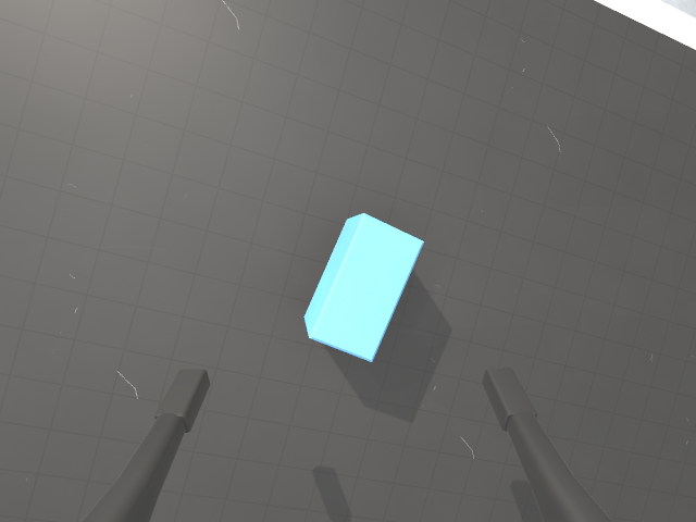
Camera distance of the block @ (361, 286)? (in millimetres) 154 mm.
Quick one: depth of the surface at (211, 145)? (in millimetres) 182 mm.
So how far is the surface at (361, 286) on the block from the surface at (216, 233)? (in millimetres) 86 mm.
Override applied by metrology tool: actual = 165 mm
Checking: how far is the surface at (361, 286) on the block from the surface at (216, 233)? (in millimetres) 165 mm.
